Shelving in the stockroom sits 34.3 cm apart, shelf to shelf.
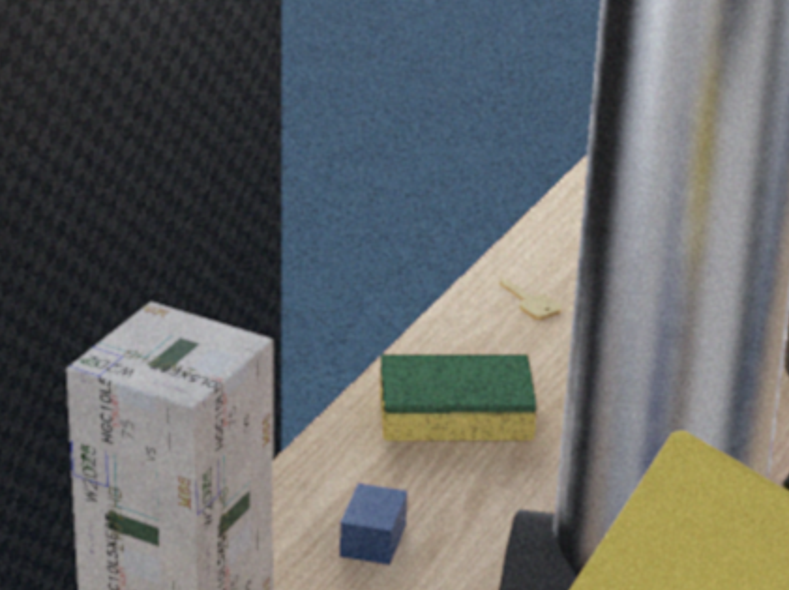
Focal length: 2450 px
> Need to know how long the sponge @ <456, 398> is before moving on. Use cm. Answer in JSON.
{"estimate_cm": 8.9}
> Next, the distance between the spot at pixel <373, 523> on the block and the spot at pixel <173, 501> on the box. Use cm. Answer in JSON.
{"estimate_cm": 18.4}
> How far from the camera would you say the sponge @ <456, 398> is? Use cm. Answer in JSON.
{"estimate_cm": 142}
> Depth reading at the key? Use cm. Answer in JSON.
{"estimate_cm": 155.9}
